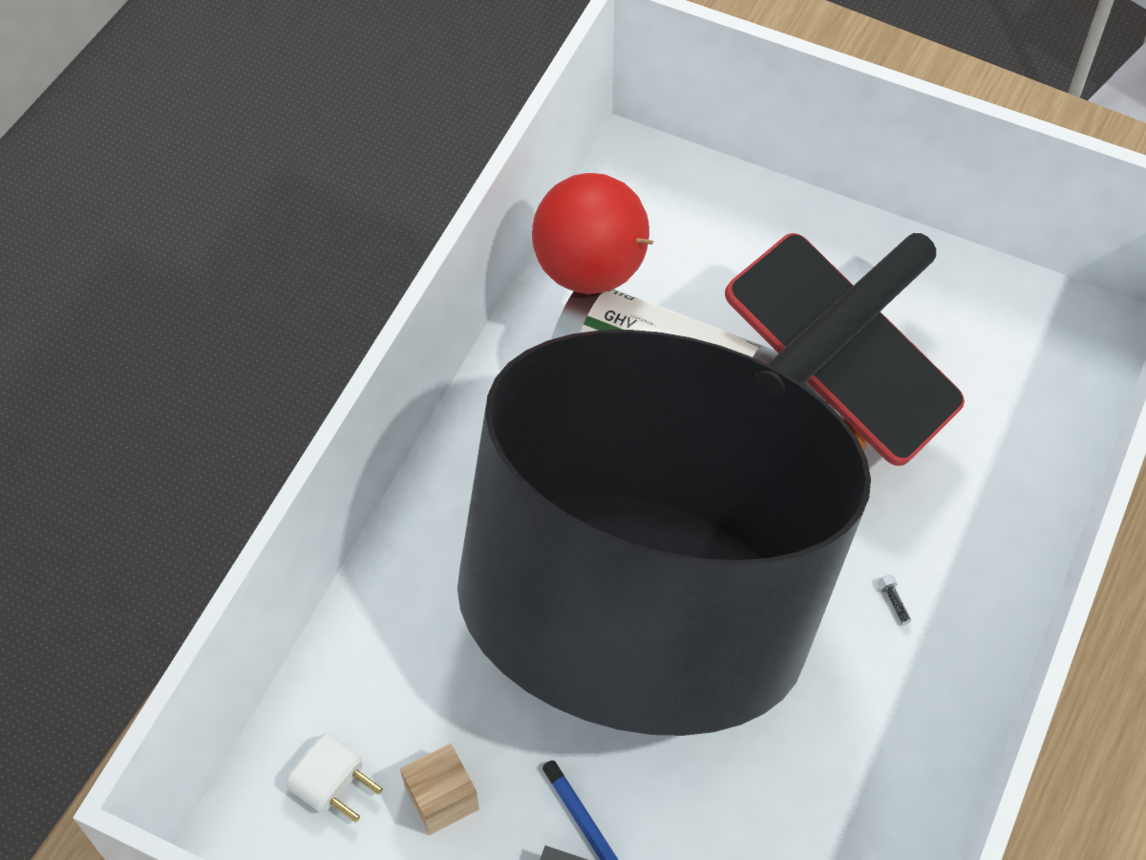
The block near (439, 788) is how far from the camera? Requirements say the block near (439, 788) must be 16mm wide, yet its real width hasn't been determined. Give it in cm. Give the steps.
Real span ~ 3.2 cm
Endpoints: (412, 803), (467, 774)
Span in the image = sqrt((467 - 412)**2 + (803 - 774)**2) = 62 px
Focal length ~ 1780 px
Distance from the camera = focal length * real span / span in the image = 1780 * 3.2 / 62 = 91.9 cm
